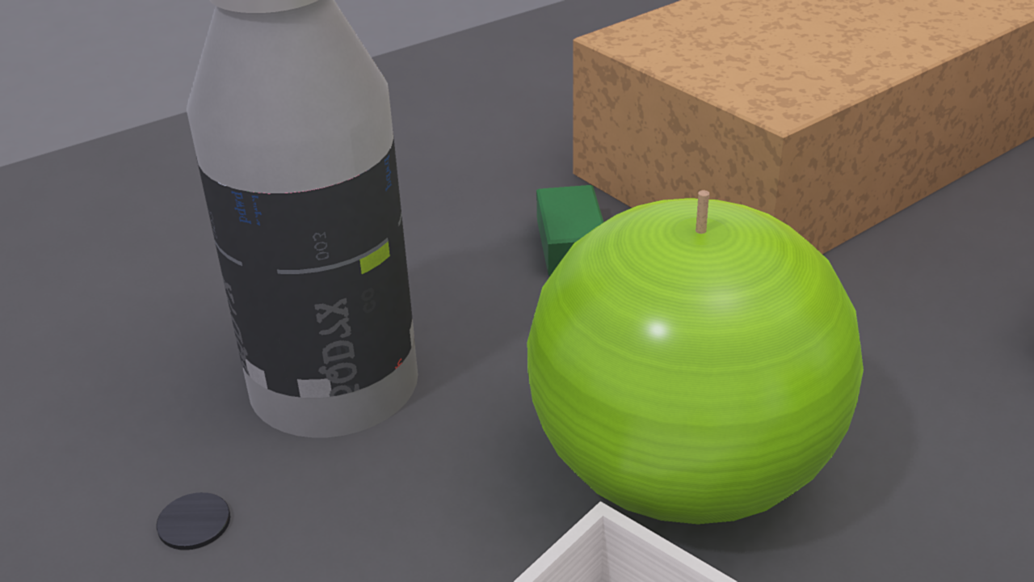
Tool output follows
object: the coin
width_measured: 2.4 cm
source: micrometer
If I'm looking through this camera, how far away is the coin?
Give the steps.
Physical size = 2.4 cm (your figure)
Endpoints: (157, 533), (229, 509)
Size in the image = √((229 − 157)² + (533 − 509)²) = 76 px
Focal length ≈ 1150 px
Distance from the camera = focal length × physical size ÷ size in the image = 1150 × 2.4 ÷ 76 = 36.3 cm
